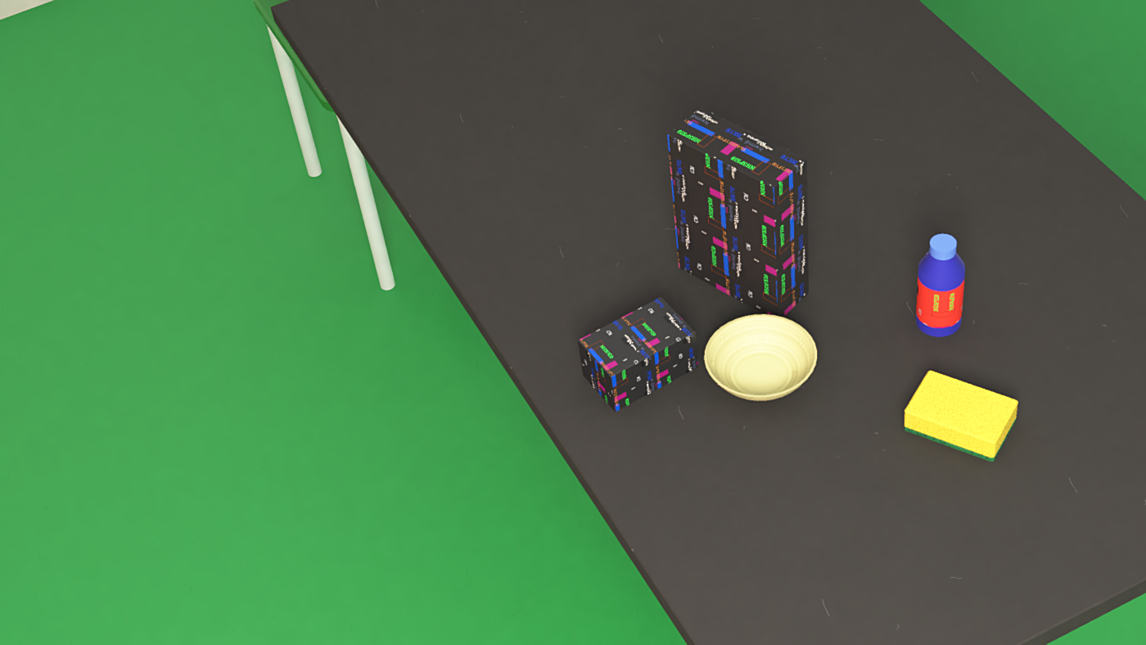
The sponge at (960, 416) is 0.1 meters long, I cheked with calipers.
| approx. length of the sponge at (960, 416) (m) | 0.1 |
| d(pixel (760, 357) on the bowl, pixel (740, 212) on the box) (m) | 0.16 |
